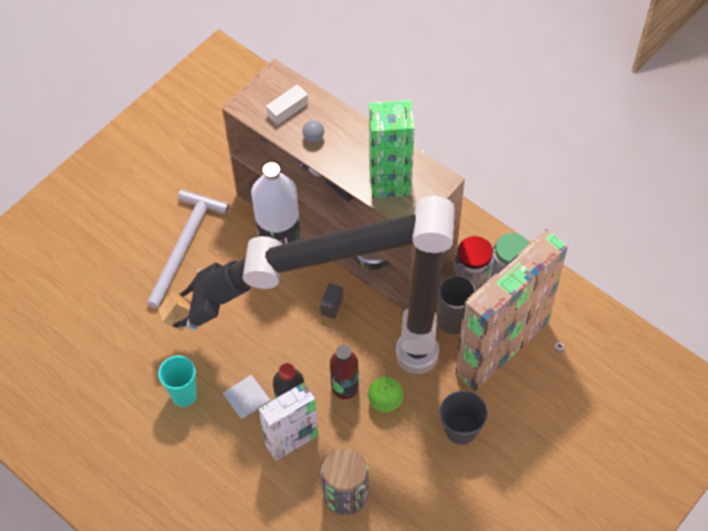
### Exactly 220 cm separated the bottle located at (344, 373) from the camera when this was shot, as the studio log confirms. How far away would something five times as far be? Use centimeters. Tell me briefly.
Going by the figure you gave, it's 1100 cm.

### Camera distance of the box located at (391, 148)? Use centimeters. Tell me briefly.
Depth: 205 cm.

